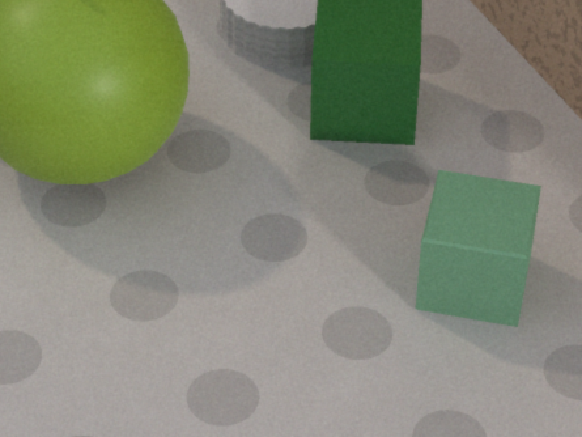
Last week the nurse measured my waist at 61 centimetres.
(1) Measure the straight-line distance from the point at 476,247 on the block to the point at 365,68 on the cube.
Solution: About 7 centimetres
